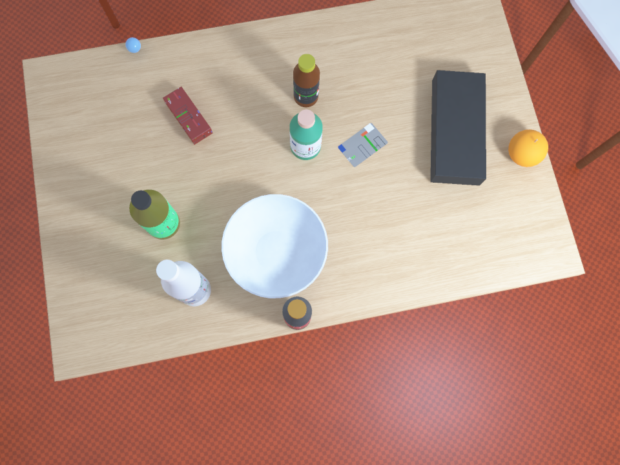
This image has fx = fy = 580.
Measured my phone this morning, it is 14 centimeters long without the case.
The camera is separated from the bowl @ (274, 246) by 108.5 centimeters.
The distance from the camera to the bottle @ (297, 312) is 92 centimeters.
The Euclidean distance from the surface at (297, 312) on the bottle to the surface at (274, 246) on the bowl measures 20 centimeters.
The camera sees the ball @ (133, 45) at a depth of 114.9 centimeters.
